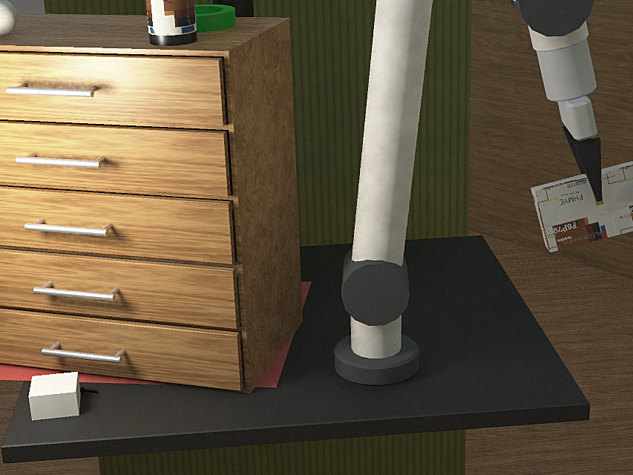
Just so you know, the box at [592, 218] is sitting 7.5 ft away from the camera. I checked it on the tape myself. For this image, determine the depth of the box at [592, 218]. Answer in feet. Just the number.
7.5
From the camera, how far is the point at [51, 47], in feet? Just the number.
7.3
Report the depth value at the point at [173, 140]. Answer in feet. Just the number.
7.2
